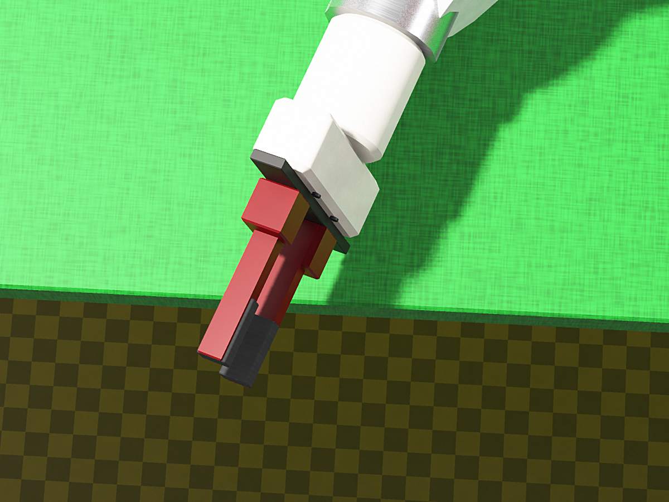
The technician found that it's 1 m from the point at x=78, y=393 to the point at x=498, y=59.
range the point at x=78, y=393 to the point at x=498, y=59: 1 m
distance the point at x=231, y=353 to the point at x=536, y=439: 1.08 m
